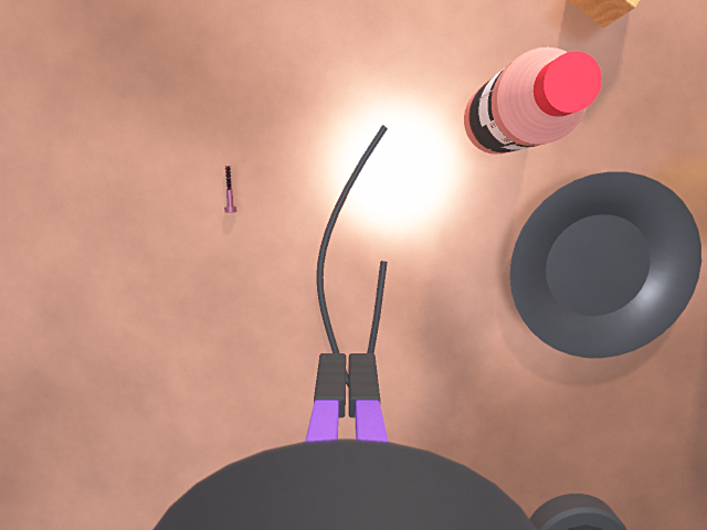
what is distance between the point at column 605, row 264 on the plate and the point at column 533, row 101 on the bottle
180mm.
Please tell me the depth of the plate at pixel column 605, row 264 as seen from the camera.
342mm.
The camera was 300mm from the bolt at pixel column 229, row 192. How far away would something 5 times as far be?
1500mm.
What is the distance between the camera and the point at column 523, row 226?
297mm.
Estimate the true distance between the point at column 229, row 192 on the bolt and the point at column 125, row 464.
248mm.
